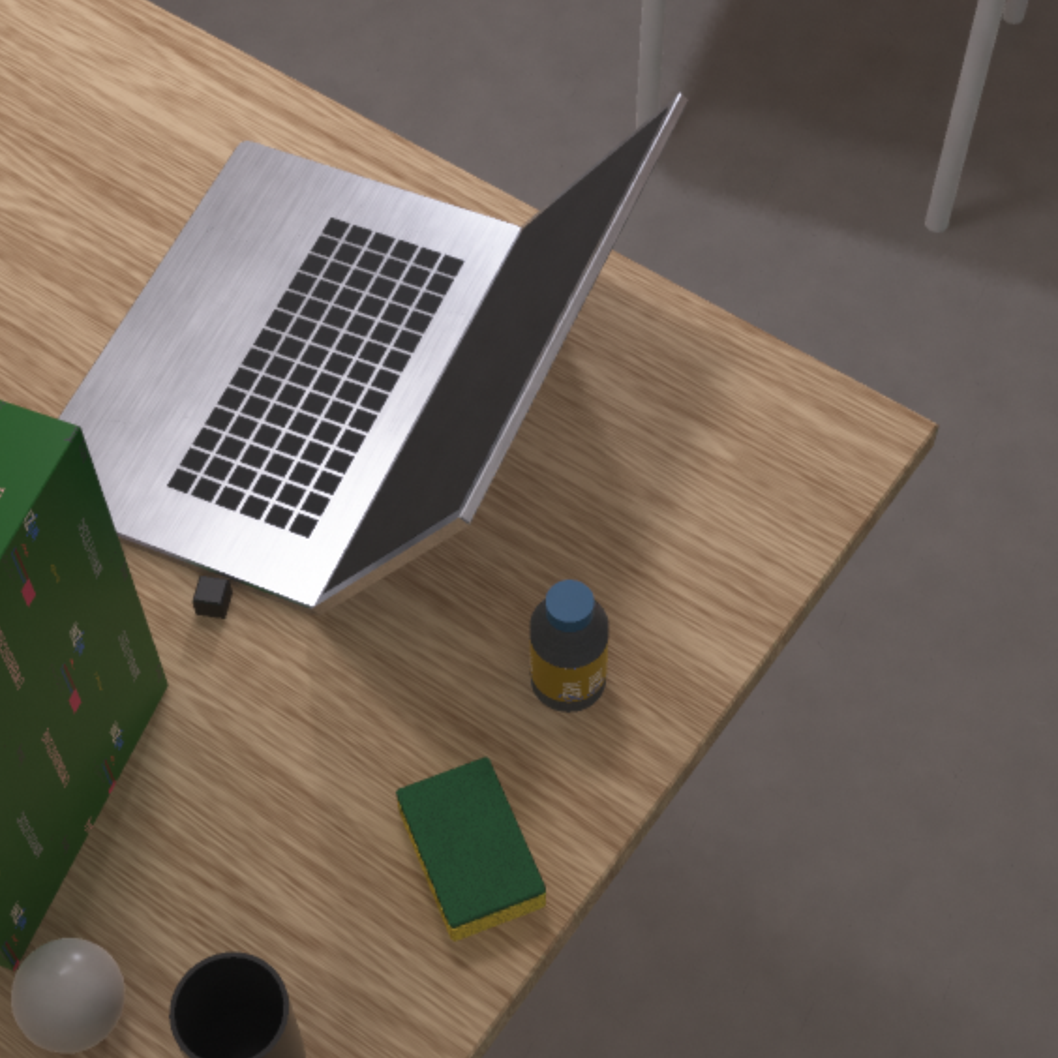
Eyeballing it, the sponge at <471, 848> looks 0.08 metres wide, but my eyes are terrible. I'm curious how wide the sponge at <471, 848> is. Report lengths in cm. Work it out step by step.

Distance ≈ 125.5 cm
Opposite edges: (423, 867), (519, 828)
Apparent size = √((519 − 423)² + (867 − 828)²) = 104 px
Focal length ≈ 2040 px
True size = distance × apparent size ÷ focal length = 125.5 × 104 ÷ 2040 = 6.4 cm
